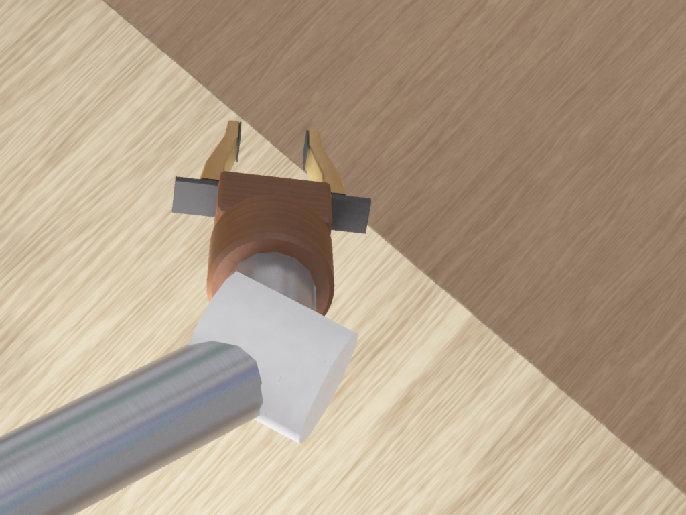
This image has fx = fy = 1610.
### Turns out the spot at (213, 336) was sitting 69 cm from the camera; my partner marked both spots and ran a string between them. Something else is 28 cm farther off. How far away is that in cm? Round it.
97 cm

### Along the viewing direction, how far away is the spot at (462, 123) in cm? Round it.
about 179 cm

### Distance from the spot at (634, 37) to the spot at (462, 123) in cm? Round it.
about 22 cm

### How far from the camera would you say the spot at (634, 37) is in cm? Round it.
about 182 cm

